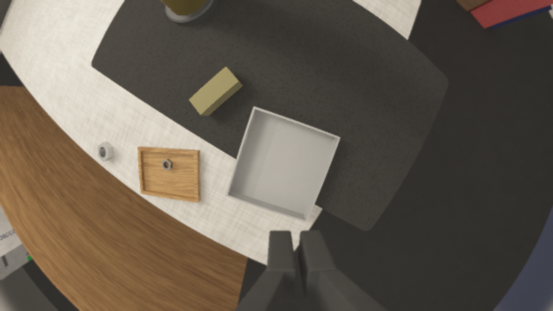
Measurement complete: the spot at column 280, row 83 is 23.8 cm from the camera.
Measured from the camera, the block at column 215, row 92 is 21.3 cm away.
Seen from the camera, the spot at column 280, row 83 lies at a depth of 23.8 cm.
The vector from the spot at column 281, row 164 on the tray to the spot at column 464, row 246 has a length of 148.6 cm.
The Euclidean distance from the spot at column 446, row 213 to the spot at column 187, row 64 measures 126.4 cm.
